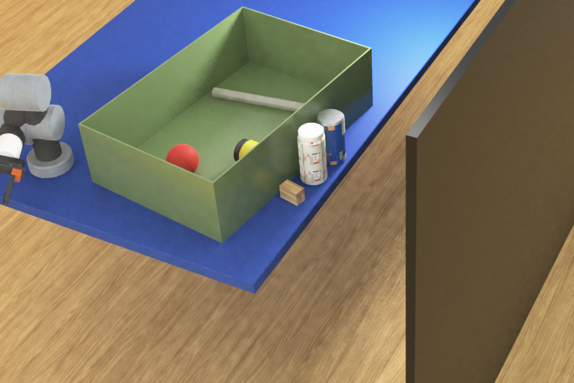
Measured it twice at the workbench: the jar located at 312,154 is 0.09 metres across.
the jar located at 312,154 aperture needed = 0.09 metres.
